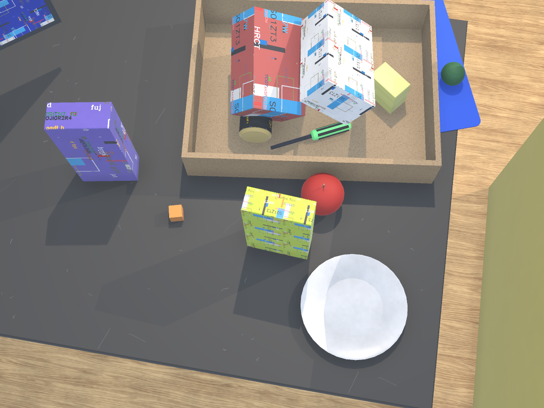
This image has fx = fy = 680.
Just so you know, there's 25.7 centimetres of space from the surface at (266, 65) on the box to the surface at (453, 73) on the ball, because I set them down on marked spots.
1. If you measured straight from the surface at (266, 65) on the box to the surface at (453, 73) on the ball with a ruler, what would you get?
25.7 centimetres.
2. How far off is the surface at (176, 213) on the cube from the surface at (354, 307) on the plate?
25.1 centimetres.
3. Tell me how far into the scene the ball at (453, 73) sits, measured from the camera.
91.1 centimetres.
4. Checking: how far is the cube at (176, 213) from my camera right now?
86.7 centimetres.
